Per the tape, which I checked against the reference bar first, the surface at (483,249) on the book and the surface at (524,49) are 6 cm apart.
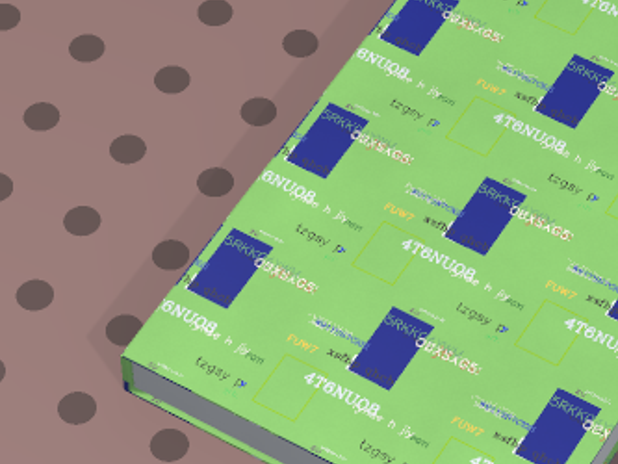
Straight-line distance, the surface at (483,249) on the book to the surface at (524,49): 6 cm.
